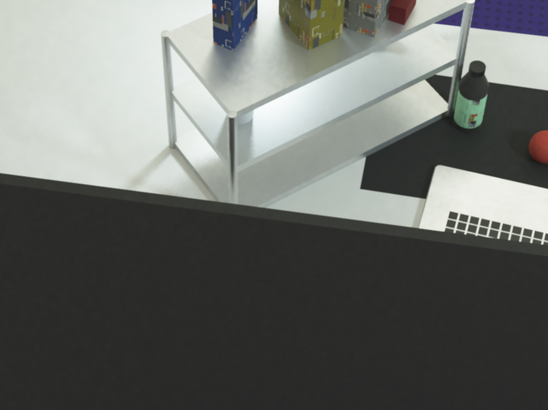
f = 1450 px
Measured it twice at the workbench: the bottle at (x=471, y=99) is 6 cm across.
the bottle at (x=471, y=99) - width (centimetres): 6
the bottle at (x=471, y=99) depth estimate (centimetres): 305
